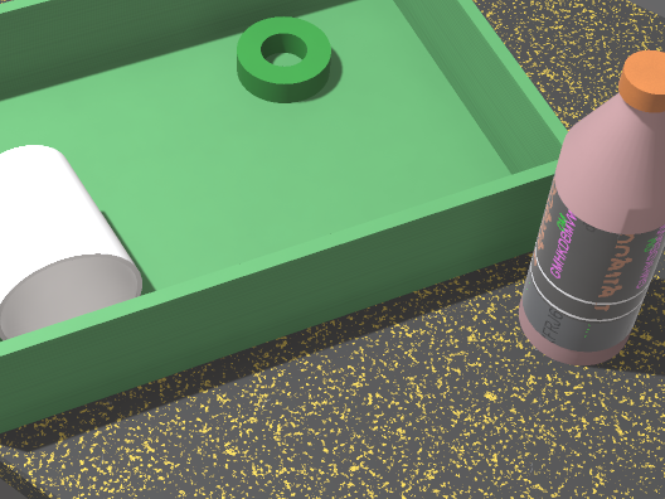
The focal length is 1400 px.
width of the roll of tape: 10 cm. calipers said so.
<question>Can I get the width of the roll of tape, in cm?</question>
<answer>10 cm, as you mentioned.</answer>
